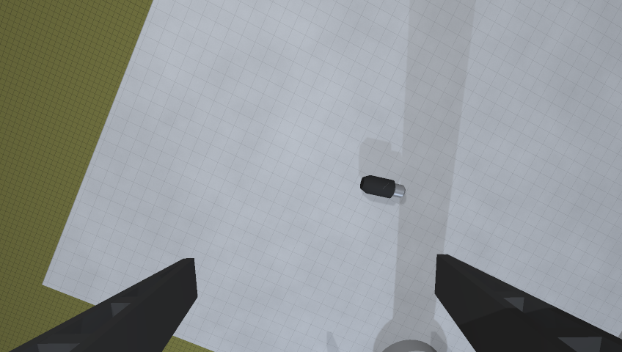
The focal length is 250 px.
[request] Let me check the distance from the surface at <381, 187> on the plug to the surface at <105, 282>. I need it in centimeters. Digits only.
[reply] 32.6
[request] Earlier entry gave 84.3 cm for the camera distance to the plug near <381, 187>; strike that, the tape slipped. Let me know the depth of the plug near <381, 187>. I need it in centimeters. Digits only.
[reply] 26.1
